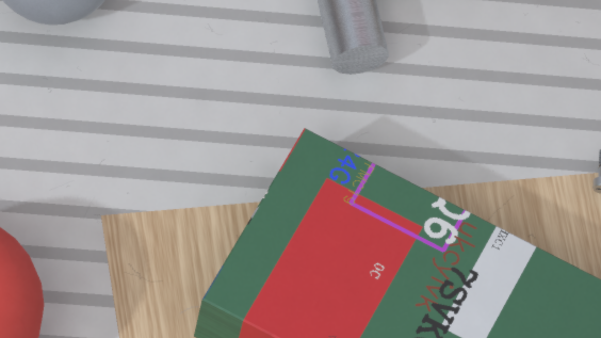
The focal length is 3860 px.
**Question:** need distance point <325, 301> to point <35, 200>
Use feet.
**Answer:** 0.5

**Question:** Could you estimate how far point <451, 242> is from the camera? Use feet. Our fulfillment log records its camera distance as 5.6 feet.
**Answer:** 5.6

